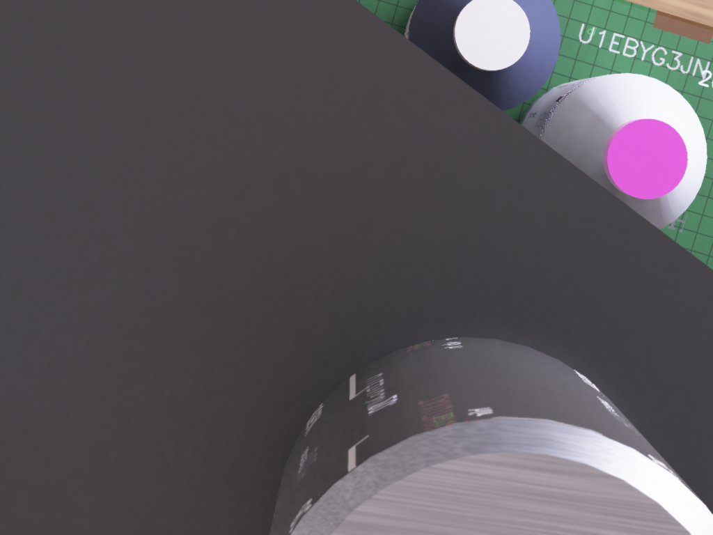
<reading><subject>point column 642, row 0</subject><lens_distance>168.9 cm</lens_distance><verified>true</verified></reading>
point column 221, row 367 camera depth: 41.7 cm
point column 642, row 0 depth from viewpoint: 168.9 cm
